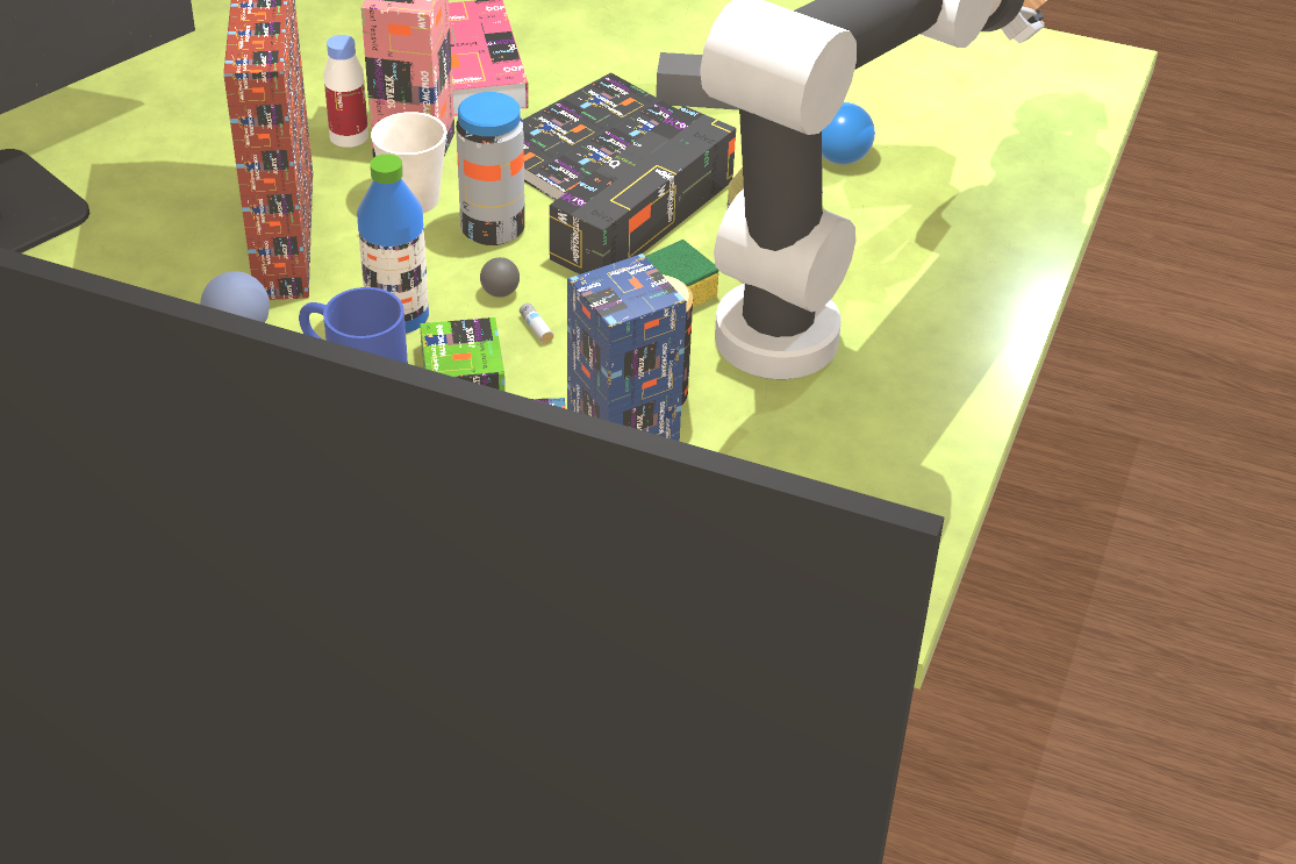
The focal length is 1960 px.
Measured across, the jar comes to 0.07 metres.
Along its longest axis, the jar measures 0.16 metres.
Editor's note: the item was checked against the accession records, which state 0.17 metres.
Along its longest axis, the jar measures 0.17 metres.
